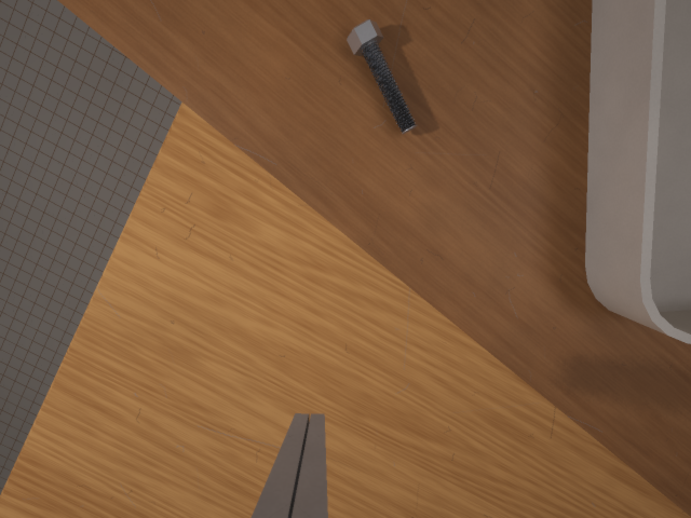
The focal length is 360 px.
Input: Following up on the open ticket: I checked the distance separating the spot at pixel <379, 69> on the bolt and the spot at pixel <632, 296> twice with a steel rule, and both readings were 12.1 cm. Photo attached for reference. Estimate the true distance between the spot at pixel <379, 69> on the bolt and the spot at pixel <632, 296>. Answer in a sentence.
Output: The segment joining the spot at pixel <379, 69> on the bolt and the spot at pixel <632, 296> has a length of 12.1 cm.
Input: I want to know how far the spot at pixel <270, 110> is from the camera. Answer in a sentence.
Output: The camera depth at the spot at pixel <270, 110> is 14.1 cm.
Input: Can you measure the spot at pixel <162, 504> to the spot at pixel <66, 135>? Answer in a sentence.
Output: A string stretched from the spot at pixel <162, 504> to the spot at pixel <66, 135> would measure 71.5 cm.
